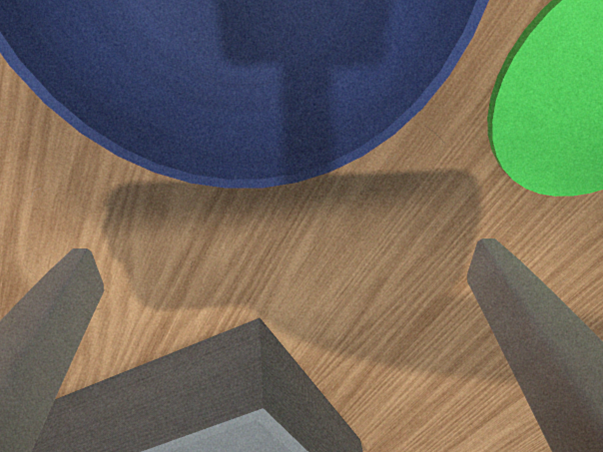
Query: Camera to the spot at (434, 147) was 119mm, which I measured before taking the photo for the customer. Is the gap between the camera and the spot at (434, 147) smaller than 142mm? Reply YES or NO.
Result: YES
